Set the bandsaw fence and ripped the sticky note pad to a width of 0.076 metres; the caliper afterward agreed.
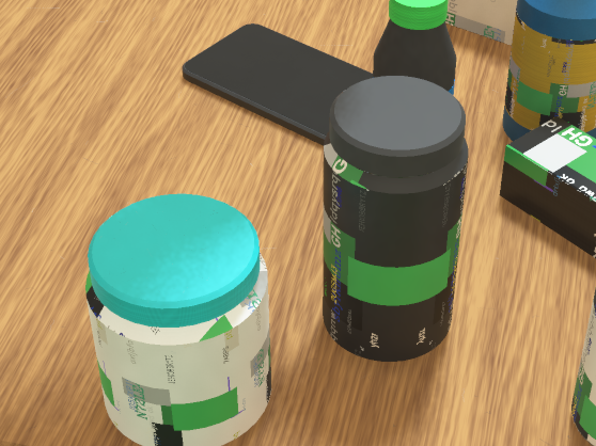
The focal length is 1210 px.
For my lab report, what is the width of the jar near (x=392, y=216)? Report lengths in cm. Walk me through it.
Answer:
Distance from the camera ≈ 55.1 cm
Edges: (324, 217), (461, 219)
Span in the image = √((461 - 324)² + (219 - 217)²) = 137 px
True span = distance from the camera × span in the image / focal length = 55.1 × 137 / 1210 = 6.2 cm
